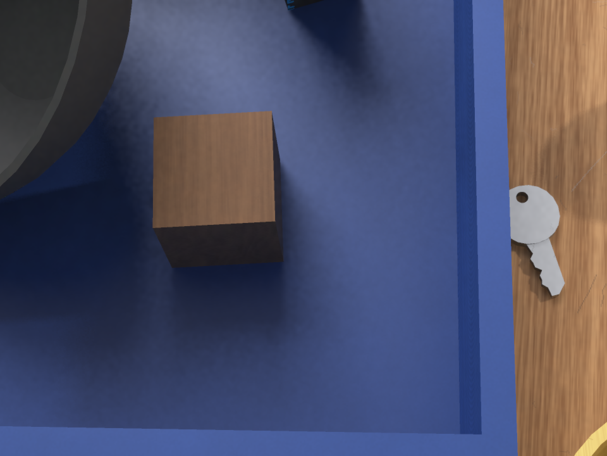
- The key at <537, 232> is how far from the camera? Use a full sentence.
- The camera is separated from the key at <537, 232> by 0.382 metres.
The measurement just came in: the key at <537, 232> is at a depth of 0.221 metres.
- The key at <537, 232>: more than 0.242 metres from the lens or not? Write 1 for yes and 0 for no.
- 0
